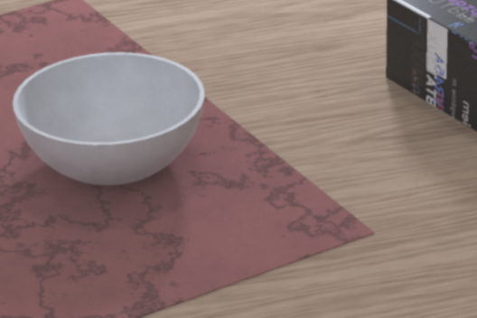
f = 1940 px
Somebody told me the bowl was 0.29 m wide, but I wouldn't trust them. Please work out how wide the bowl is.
Close to 0.12 m.

